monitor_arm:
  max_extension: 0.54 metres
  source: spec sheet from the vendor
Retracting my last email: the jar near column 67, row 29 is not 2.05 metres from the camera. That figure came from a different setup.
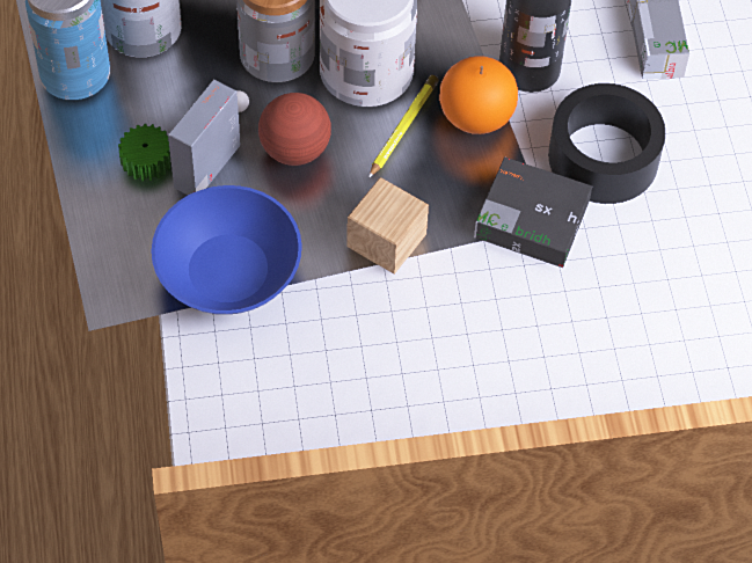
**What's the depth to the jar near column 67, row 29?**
About 1.77 metres.

